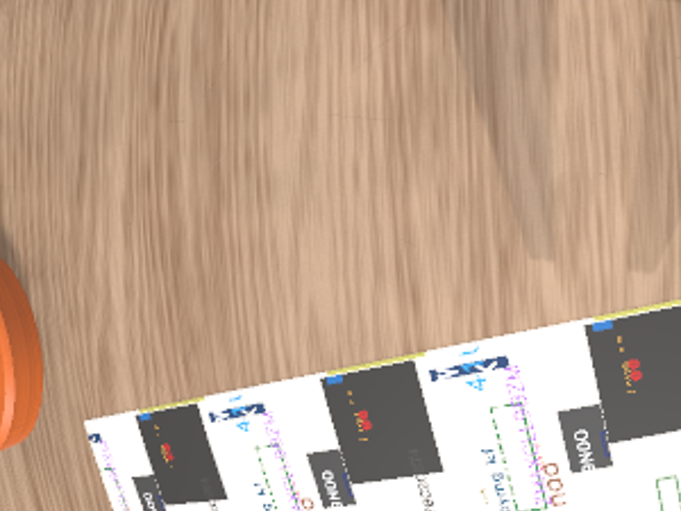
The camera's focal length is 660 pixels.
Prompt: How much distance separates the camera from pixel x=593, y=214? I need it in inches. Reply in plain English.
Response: The depth at pixel x=593, y=214 is 6.8 in.

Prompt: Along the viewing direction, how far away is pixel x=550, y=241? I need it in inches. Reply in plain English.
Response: The camera sees pixel x=550, y=241 at a depth of 7 in.

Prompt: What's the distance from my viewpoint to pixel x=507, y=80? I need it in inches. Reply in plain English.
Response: Along the camera's viewing axis, pixel x=507, y=80 is 7.1 in out.

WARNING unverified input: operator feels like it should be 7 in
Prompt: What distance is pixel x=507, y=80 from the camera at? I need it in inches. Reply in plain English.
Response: Measured from the camera, pixel x=507, y=80 is 7.1 in away.

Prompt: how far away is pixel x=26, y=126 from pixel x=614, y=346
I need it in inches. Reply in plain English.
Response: The straight-line distance between pixel x=614, y=346 and pixel x=26, y=126 is 9.8 in.

